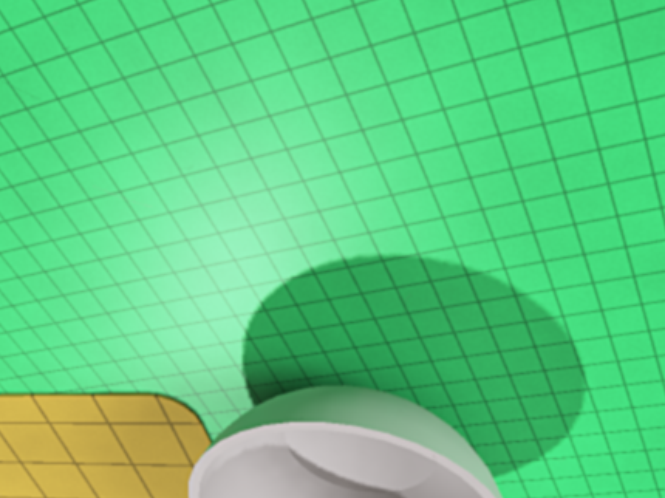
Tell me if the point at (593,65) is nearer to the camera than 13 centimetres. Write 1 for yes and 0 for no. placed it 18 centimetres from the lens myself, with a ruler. 0
